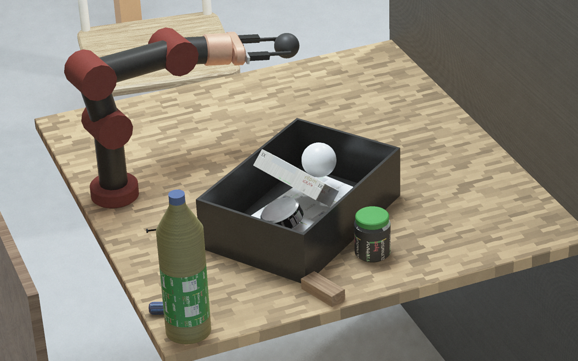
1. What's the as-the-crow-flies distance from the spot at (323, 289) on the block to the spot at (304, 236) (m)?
0.11 m
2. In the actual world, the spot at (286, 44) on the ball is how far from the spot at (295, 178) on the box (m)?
0.38 m
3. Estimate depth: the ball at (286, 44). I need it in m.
3.58 m
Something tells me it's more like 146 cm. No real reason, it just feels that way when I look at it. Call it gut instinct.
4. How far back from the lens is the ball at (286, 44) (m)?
3.58 m
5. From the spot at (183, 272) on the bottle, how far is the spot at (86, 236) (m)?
1.9 m
